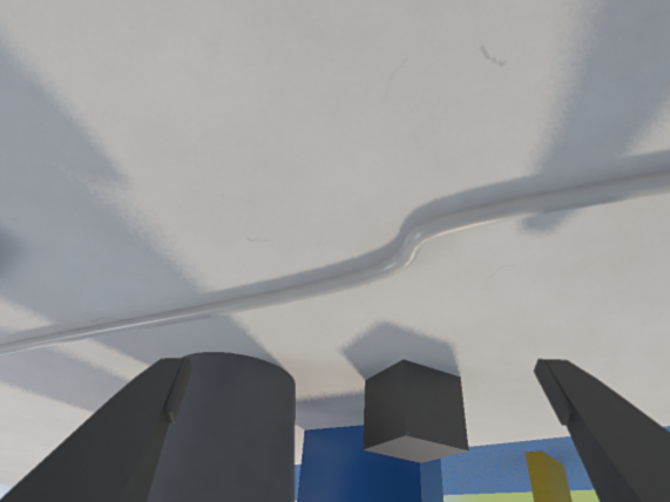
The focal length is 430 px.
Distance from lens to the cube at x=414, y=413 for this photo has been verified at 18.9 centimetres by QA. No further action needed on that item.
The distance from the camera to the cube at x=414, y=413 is 18.9 centimetres.
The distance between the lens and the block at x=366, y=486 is 26.5 centimetres.
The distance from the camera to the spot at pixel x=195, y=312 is 17.1 centimetres.
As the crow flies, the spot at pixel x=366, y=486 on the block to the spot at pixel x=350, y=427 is 3.8 centimetres.
